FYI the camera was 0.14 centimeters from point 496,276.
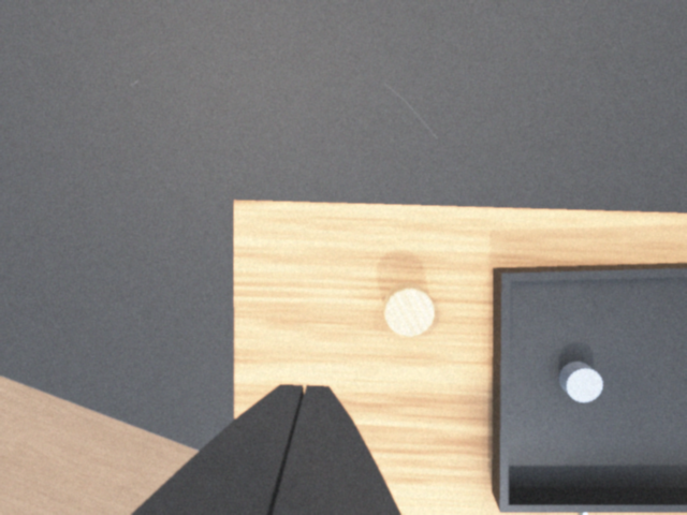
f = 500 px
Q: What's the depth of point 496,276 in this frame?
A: That 0.14 centimeters doesn't fit this picture. I'd estimate 34.1 centimeters.
